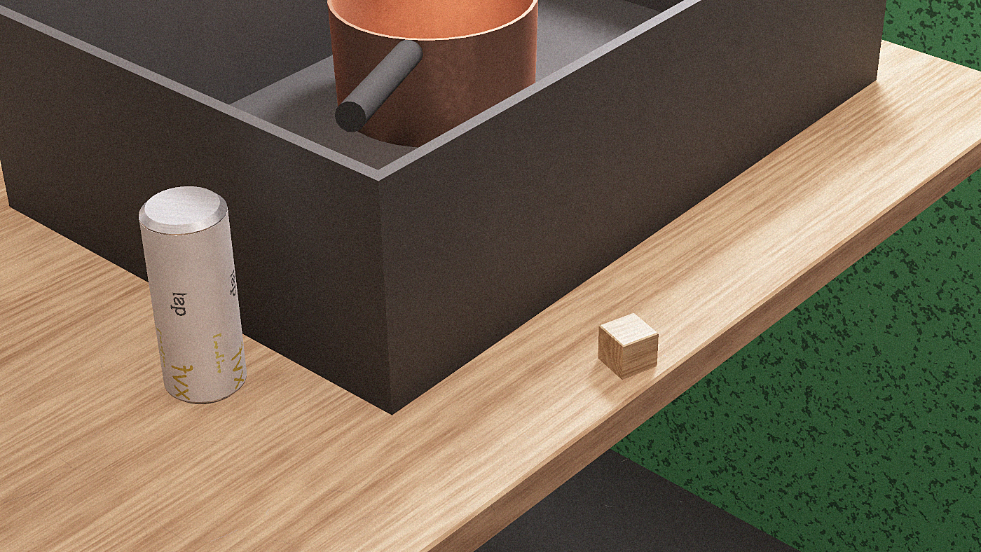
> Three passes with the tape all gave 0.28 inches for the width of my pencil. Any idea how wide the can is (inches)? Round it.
~2 inches
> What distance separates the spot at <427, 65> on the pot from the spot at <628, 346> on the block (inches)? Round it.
~13 inches
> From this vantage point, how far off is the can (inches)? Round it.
~40 inches
